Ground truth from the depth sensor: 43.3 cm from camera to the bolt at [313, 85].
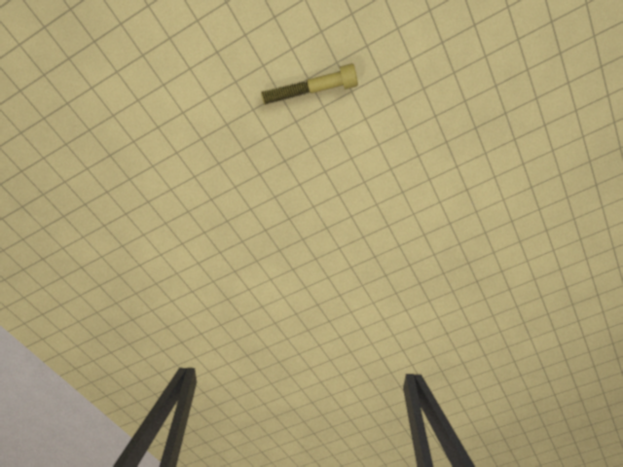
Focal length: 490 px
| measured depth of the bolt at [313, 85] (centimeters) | 43.3 |
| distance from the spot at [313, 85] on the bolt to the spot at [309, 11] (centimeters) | 6 |
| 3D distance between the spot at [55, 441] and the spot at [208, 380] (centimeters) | 239.5 |
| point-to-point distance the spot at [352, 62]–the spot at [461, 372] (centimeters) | 42.4 |
